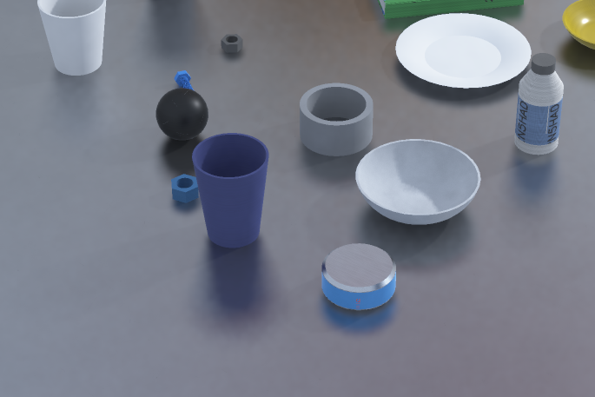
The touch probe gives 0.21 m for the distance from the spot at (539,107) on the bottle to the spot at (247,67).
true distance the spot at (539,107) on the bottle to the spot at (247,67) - 0.21 m
